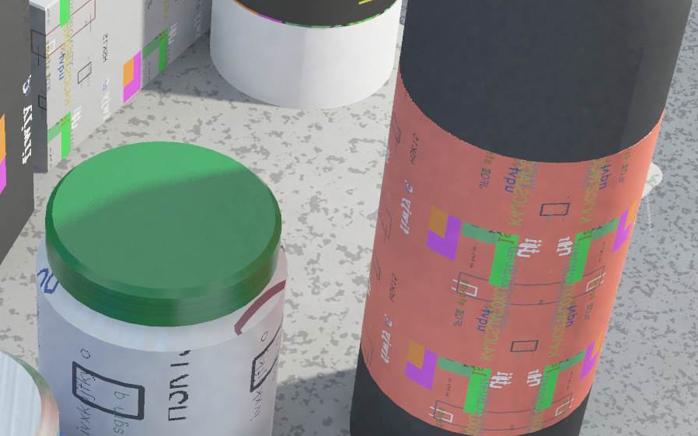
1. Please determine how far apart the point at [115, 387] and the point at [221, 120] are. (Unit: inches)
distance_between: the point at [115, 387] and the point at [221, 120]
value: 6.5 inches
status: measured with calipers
6.5 inches
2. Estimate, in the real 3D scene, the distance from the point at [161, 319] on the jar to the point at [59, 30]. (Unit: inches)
around 5.4 inches
